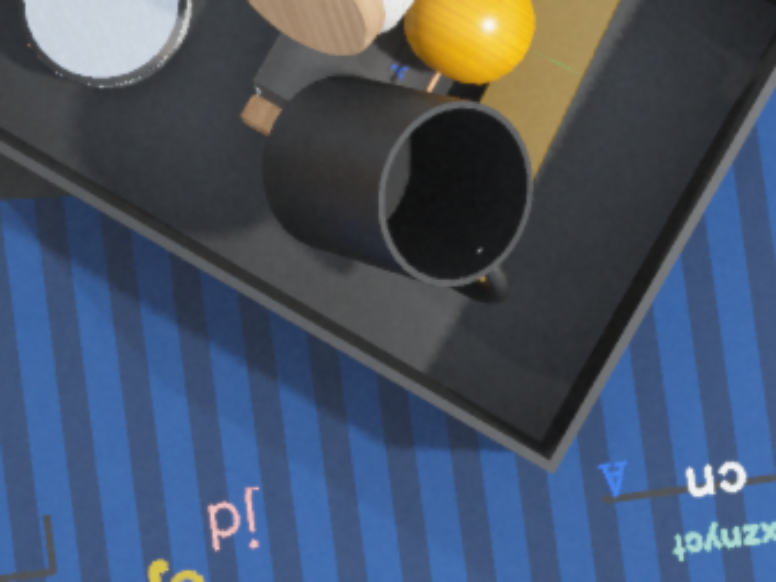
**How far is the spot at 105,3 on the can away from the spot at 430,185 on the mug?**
0.6 ft

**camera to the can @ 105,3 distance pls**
5 ft

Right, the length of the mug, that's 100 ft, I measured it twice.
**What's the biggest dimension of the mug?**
That 100 ft doesn't fit this picture. I'd estimate 0.4 ft.

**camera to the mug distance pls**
4.8 ft

